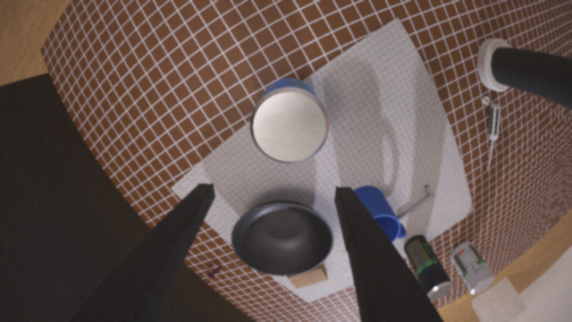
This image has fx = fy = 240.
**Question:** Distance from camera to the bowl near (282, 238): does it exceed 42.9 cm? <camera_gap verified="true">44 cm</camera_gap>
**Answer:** yes

